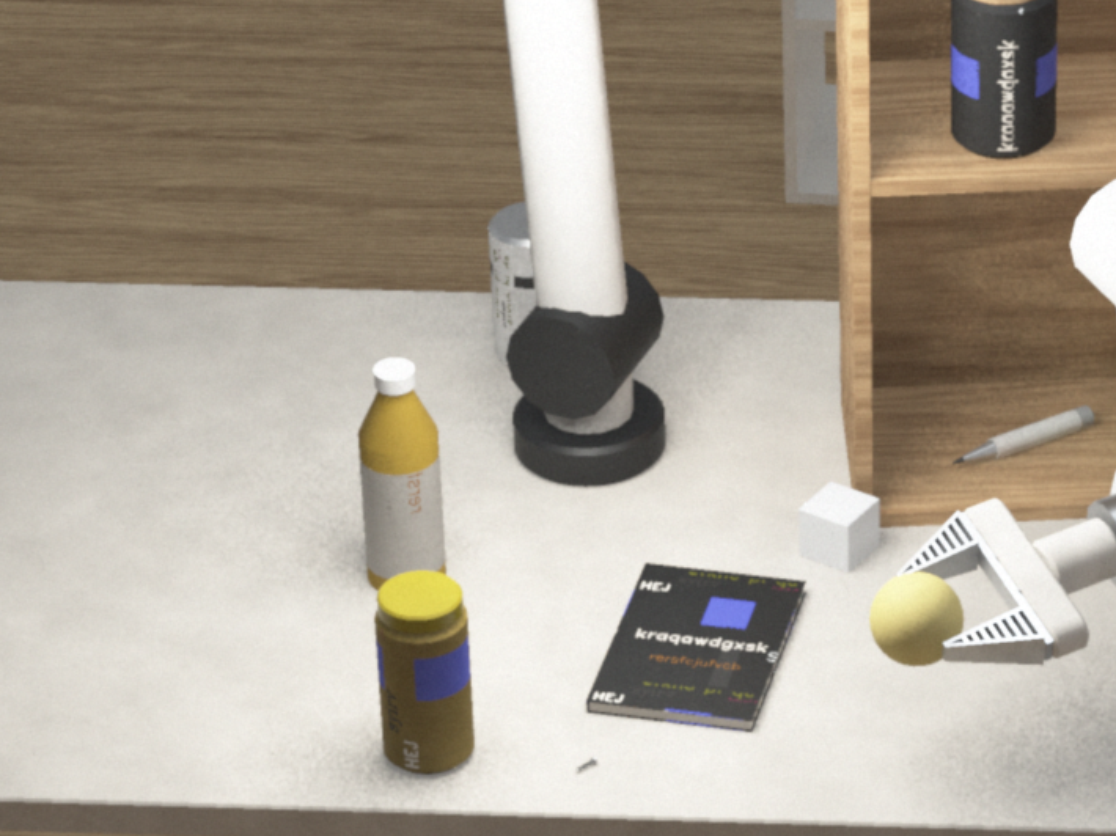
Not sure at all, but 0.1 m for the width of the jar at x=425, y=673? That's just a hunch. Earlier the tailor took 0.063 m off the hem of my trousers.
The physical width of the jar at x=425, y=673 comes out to 0.07 m.
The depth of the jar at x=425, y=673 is 4.17 m.
